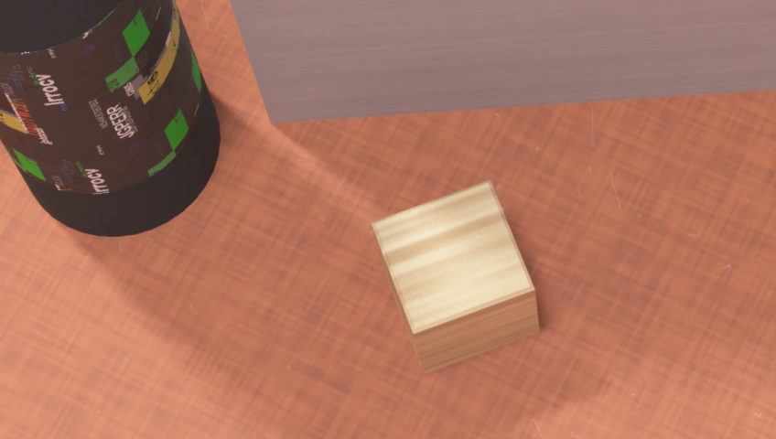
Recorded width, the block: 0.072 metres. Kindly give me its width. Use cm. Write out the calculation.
Physical size ≈ 7.2 cm (as stated)
So the width is 7.2 cm.
